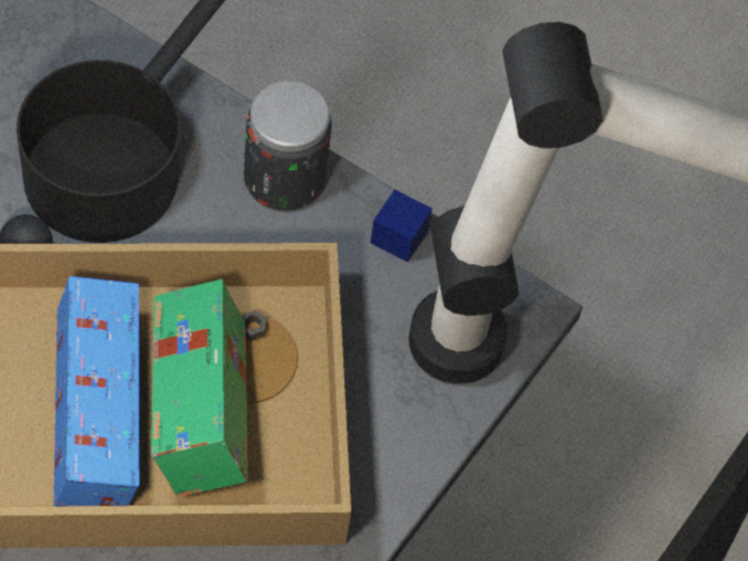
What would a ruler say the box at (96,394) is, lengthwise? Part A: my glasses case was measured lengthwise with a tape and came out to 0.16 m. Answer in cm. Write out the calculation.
Depth ≈ 231.1 cm
Edges: (95, 505), (99, 279)
Apparent size = sqrt((99 - 95)^2 + (505 - 279)^2) = 226 px
Focal length ≈ 2350 px
Actual size = depth * apparent size / focal length = 231.1 * 226 / 2350 = 22.2 cm
